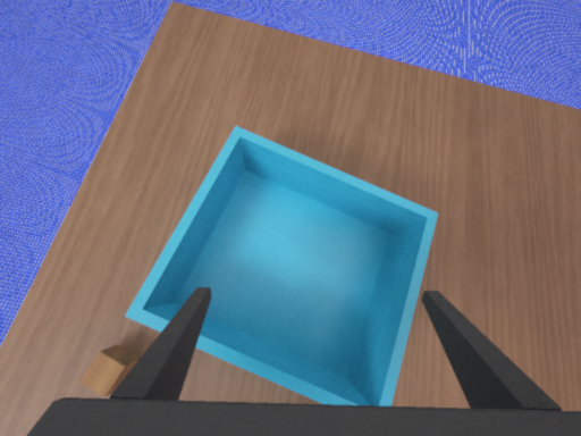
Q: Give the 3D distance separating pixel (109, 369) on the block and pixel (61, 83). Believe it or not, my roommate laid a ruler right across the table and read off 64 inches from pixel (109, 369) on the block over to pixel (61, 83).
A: The stated value is 64 inches.
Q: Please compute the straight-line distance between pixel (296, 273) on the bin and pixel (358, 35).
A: I get 69.6 inches.
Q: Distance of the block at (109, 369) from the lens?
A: The camera is 6.2 inches from the block at (109, 369).
